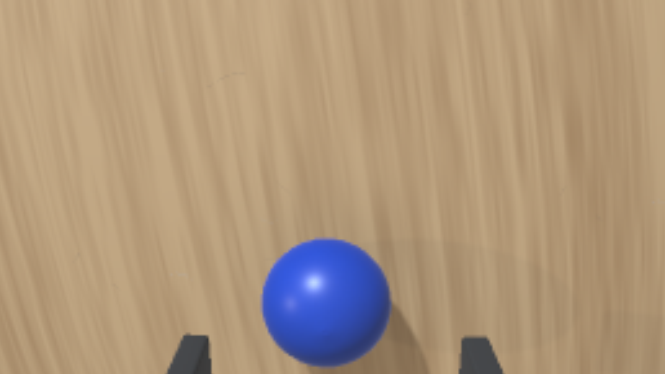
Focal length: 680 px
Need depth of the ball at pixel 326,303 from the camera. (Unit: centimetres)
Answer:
20.2
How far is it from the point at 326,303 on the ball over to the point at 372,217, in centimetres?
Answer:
4.6
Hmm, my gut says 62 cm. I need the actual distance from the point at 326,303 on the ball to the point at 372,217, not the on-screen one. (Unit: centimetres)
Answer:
4.6
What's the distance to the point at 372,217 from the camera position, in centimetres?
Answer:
23.8
